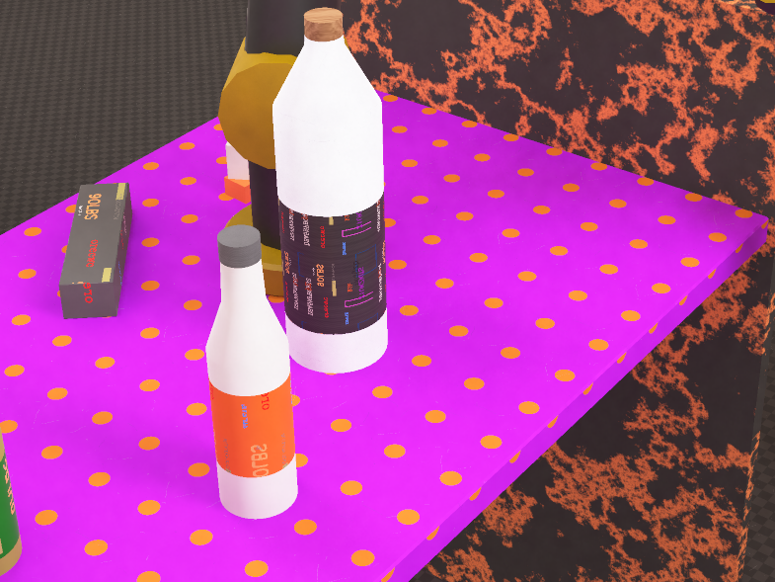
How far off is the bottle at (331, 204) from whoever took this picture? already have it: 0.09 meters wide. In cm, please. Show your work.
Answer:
Actual size = 9.0 cm (given)
Opposite edges: (278, 192), (383, 188)
Size in the image = √((383 - 278)² + (192 - 188)²) = 105 px
Focal length ≈ 1570 px
Distance from the camera = focal length × actual size / size in the image = 1570 × 9.0 / 105 = 134.6 cm
